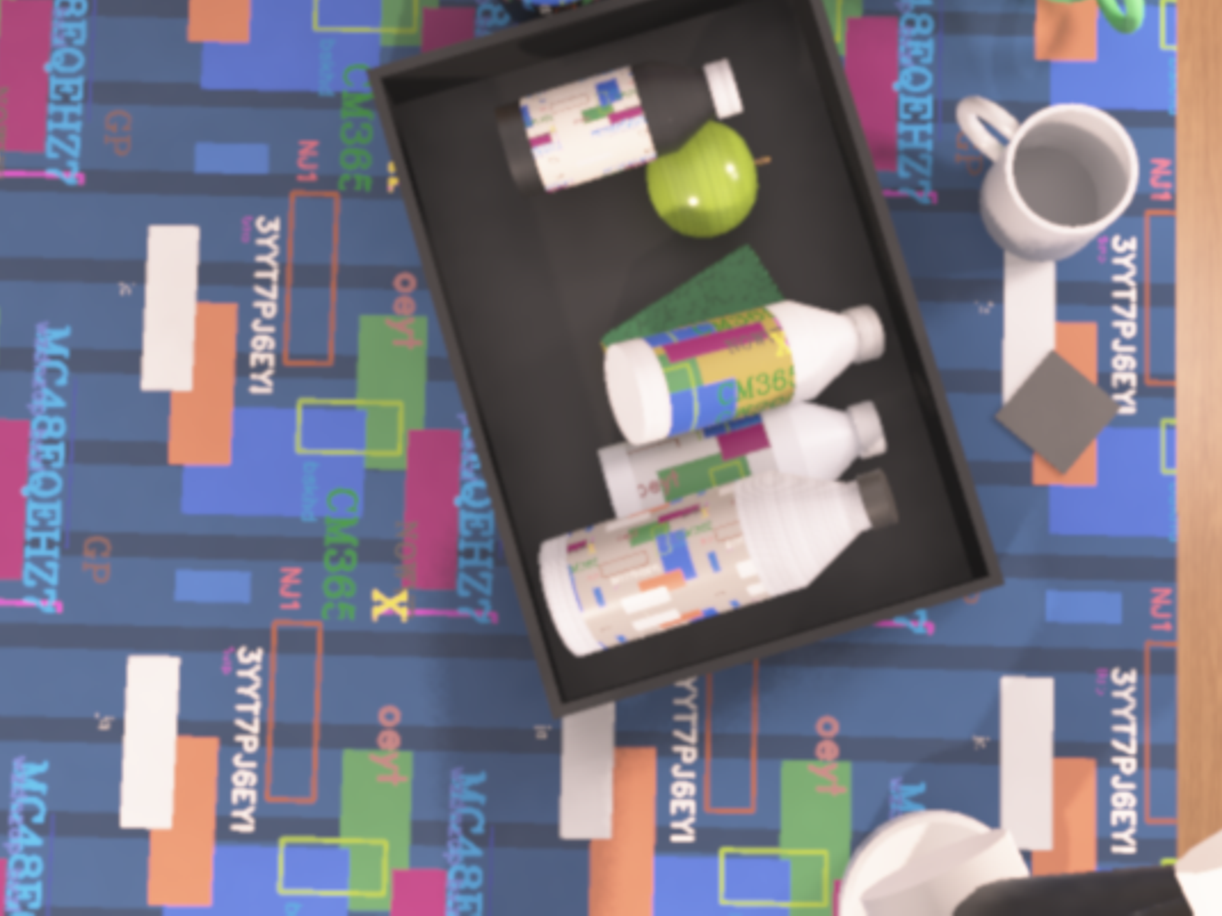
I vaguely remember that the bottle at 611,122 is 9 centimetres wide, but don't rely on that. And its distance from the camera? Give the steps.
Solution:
Actual size ≈ 5.3 cm
Edges: (606, 73), (634, 165)
Size in pixels = sqrt((634 - 606)^2 + (165 - 73)^2) = 96 px
Focal length ≈ 2270 px
Depth = focal length * actual size / size in pixels = 2270 * 5.3 / 96 = 125.3 cm
